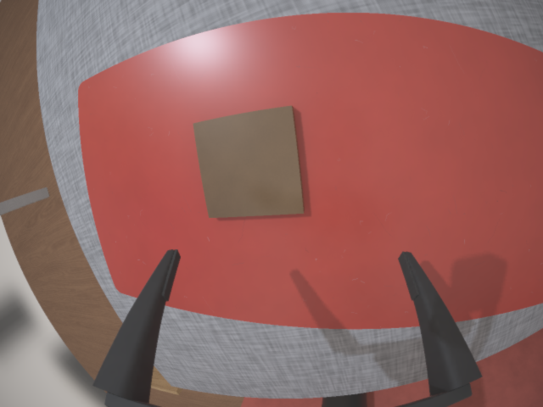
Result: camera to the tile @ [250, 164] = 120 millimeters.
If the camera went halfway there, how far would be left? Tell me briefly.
Going by the figure you gave, it's 60 millimeters.

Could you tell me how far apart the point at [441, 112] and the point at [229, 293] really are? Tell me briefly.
Straight line: 164 millimeters.

